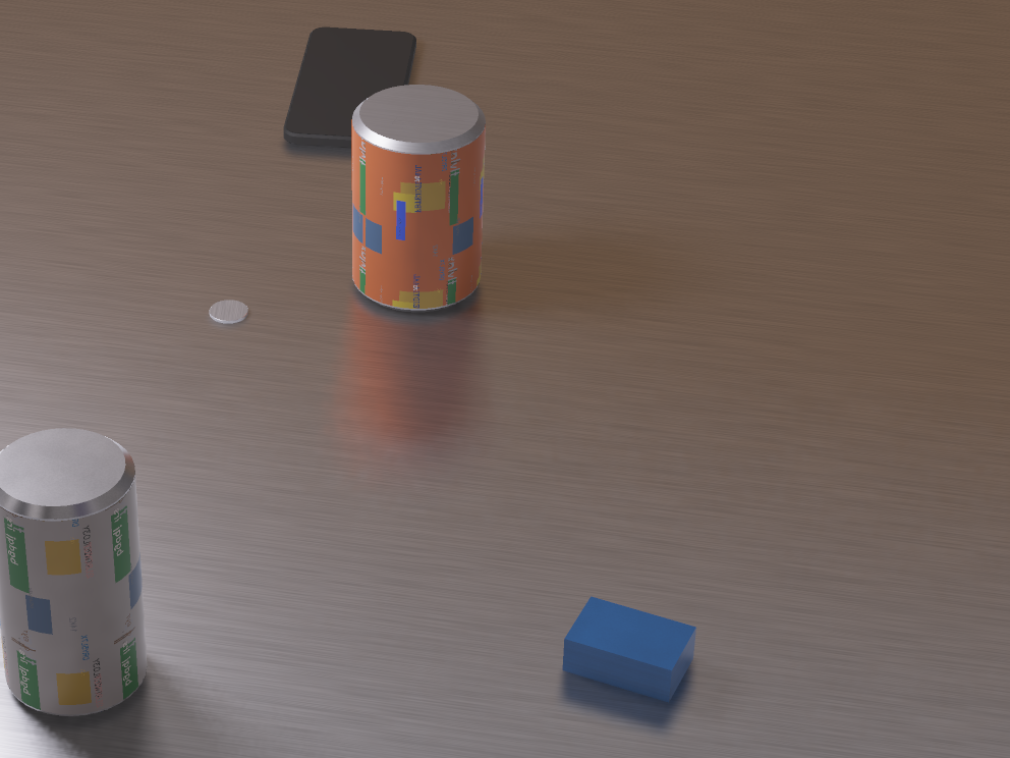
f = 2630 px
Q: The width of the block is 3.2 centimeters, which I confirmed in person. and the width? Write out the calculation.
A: Actual size = 3.2 cm (given)
So the width is 3.2 cm.
